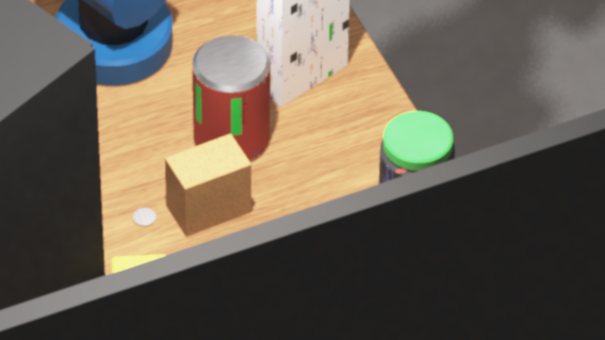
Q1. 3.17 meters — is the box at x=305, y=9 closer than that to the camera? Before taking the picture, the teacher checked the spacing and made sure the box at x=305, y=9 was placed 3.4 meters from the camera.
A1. nope

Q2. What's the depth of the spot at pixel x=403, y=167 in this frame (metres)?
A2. 3.29 meters

